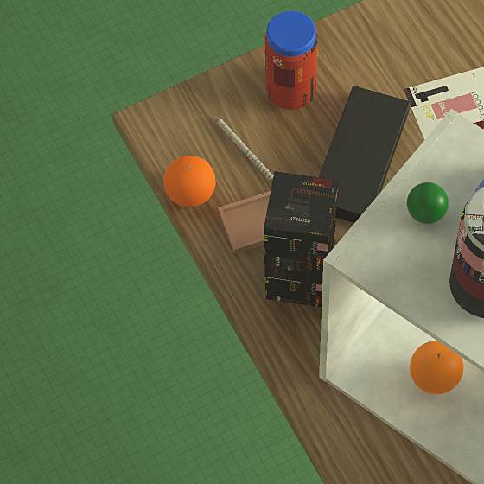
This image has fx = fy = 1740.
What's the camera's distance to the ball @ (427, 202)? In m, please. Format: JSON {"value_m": 1.76}
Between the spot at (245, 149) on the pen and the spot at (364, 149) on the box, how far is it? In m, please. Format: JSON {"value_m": 0.15}
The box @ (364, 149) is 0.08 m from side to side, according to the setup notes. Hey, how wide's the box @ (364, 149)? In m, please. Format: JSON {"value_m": 0.08}
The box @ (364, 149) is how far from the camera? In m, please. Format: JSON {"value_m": 2.25}
